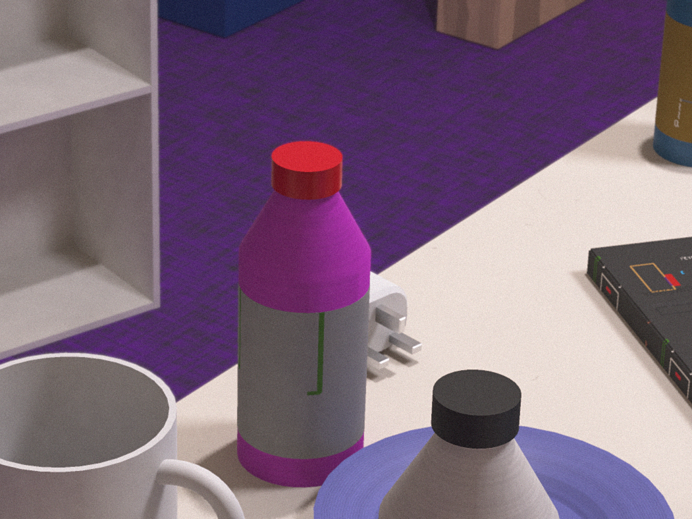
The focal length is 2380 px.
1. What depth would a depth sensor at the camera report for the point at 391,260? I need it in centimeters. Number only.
265.8
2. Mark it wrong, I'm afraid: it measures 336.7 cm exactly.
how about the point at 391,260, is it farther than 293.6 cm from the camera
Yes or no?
Yes
